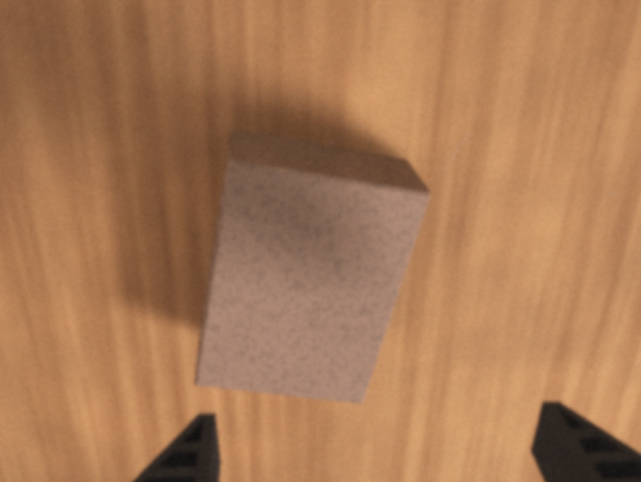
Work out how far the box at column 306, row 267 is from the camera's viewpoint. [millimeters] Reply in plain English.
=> 161mm, roughly.
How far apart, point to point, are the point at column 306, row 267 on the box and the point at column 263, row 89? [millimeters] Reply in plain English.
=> That's roughly 51mm.
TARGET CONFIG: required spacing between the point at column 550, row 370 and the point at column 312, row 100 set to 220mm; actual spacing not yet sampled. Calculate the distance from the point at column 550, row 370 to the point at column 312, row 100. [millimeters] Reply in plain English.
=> It's about 133mm.
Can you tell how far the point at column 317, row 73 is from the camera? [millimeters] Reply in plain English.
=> Somewhere near 167mm.
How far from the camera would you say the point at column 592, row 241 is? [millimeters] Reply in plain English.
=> Close to 201mm.
